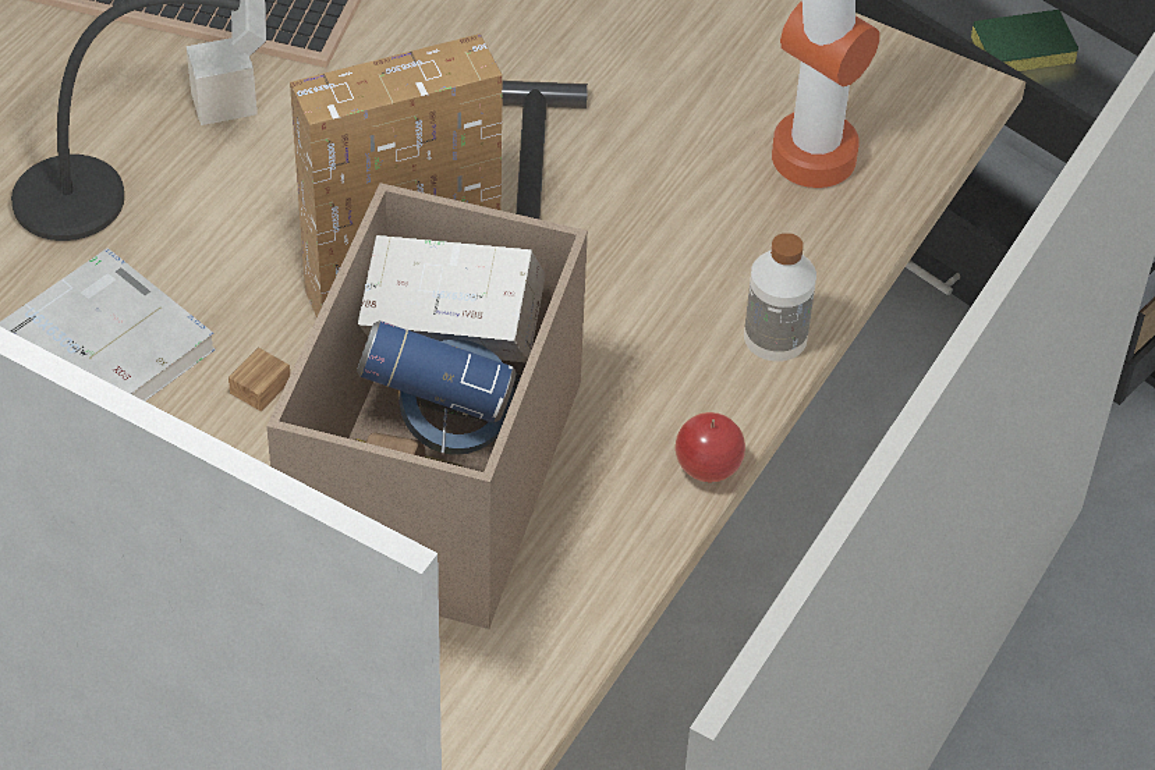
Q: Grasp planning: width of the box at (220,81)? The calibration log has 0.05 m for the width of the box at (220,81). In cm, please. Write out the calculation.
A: Actual size = 5.0 cm (as stated)
Answer: 5.0 cm
